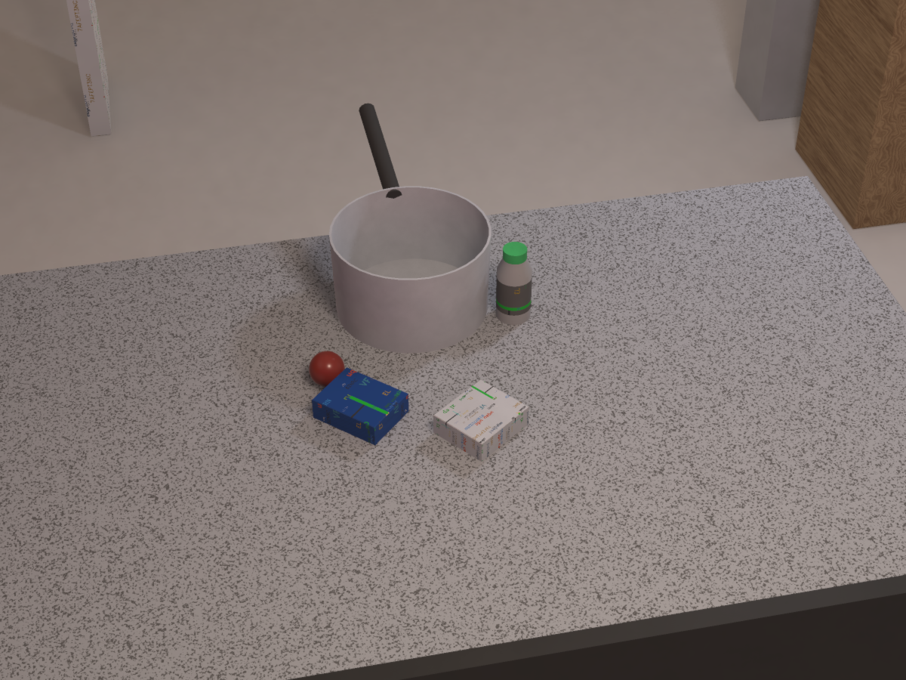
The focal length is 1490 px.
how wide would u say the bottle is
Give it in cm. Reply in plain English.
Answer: About 4 cm.
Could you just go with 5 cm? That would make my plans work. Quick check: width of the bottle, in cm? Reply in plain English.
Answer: It measures about 4 cm.
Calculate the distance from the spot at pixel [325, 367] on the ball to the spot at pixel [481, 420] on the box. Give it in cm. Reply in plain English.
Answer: About 20 cm apart.
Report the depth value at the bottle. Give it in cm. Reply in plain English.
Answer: It's roughly 184 cm from the lens.
